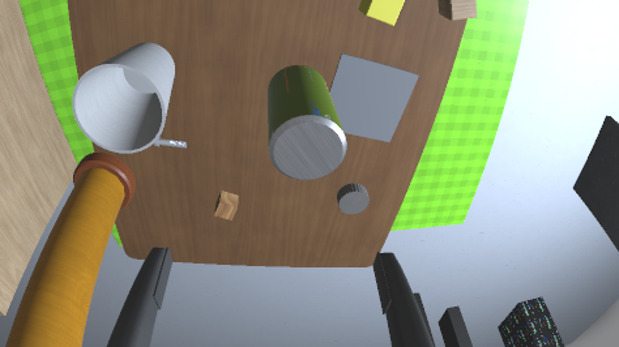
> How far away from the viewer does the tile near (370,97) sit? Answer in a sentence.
The distance between the lens and the tile near (370,97) is 397 mm.
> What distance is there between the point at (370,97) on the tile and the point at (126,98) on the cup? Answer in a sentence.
Between the point at (370,97) on the tile and the point at (126,98) on the cup, the distance is 273 mm.
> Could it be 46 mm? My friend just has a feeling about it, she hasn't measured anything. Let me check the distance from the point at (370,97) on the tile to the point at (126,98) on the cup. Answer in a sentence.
Measured in 3D, the distance from the point at (370,97) on the tile to the point at (126,98) on the cup is 273 mm.
